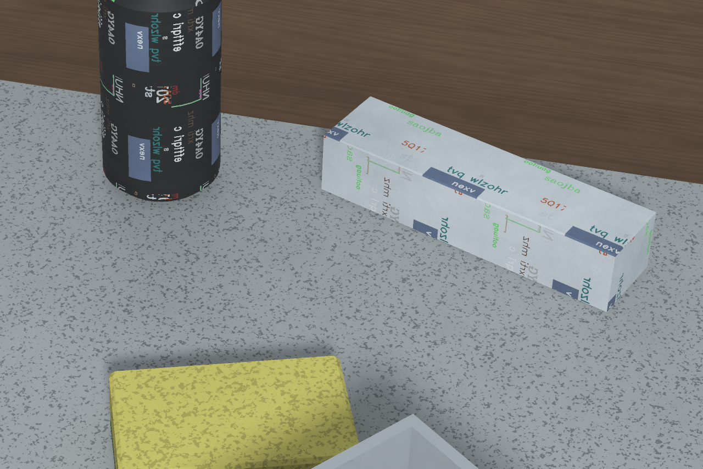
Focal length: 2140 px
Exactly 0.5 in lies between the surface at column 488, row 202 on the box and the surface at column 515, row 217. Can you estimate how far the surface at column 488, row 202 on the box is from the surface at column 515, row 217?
0.5 in.
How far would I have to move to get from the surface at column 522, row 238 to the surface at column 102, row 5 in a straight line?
7.3 in.
